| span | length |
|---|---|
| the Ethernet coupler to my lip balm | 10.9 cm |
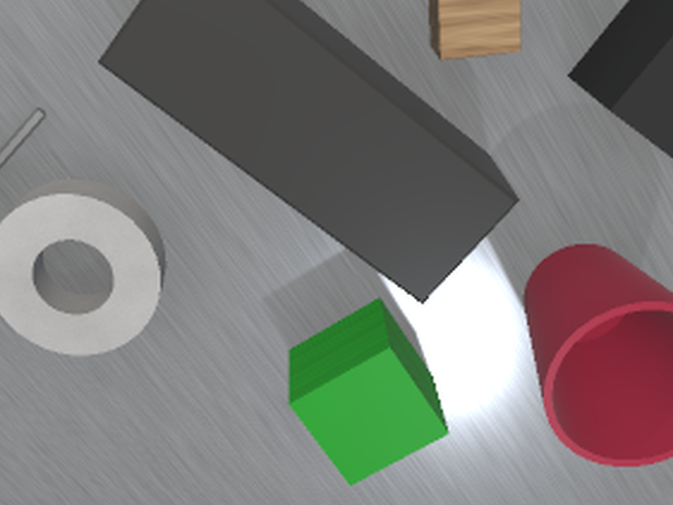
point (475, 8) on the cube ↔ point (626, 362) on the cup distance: 15.4 cm.
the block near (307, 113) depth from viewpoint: 32.3 cm.
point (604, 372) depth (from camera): 39.9 cm.
